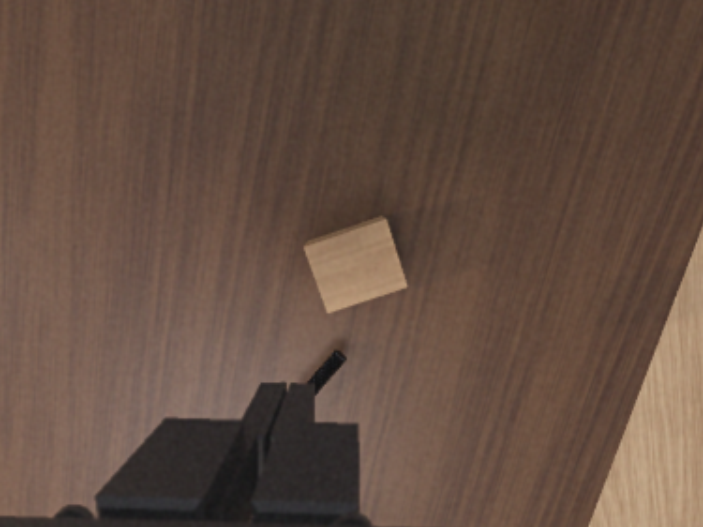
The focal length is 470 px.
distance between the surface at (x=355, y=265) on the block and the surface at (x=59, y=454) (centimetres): 14
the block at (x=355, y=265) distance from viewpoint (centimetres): 15
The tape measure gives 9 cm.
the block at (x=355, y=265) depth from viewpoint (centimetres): 9
